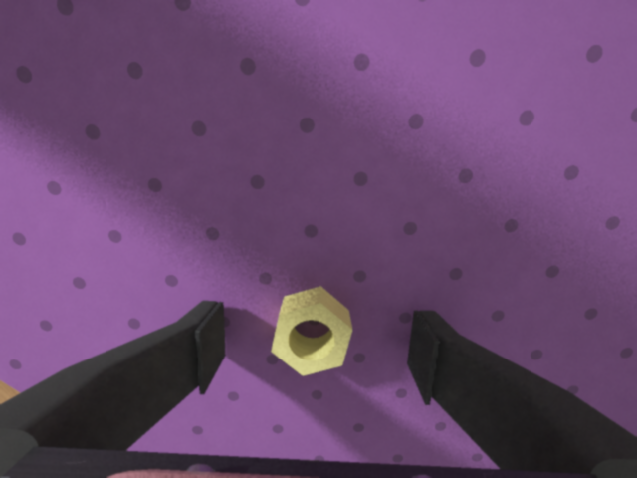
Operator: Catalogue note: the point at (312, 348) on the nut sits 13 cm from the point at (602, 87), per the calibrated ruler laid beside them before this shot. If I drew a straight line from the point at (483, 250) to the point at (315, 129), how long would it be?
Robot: 7.4 cm.
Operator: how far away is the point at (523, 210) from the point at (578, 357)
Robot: 6.8 cm.
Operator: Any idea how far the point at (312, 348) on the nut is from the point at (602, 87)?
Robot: 13 cm.
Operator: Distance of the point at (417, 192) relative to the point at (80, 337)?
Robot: 14.3 cm.
